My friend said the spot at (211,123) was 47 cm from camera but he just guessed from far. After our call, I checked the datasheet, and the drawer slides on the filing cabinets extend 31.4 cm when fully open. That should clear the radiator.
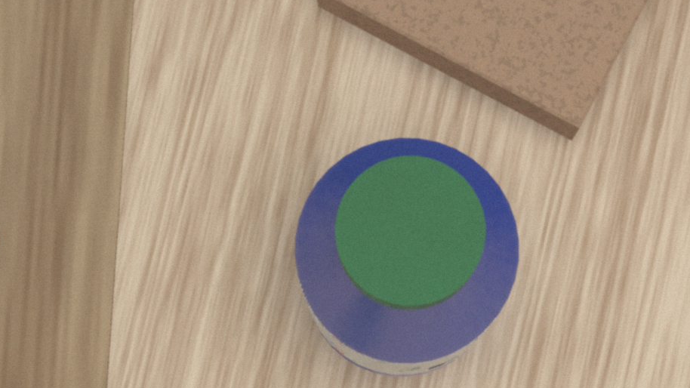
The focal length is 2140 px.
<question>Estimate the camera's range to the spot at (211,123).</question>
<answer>The z-distance from the camera to the spot at (211,123) is 55 cm.</answer>
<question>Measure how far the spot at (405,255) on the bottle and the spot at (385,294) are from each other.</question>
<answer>The straight-line distance between the spot at (405,255) on the bottle and the spot at (385,294) is 0.9 cm.</answer>
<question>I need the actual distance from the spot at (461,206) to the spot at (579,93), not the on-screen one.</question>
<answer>A straight line from the spot at (461,206) to the spot at (579,93) would be 11.1 cm long.</answer>
